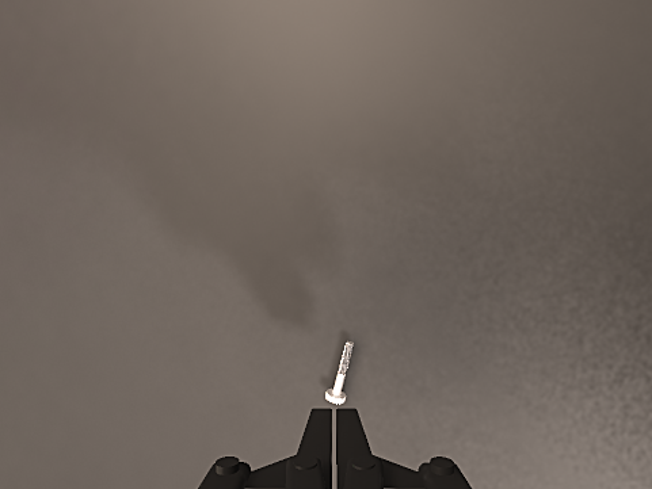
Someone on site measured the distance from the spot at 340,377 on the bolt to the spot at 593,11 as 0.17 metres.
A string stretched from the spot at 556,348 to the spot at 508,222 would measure 0.052 metres.
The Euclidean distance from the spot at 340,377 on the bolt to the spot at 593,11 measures 0.17 metres.
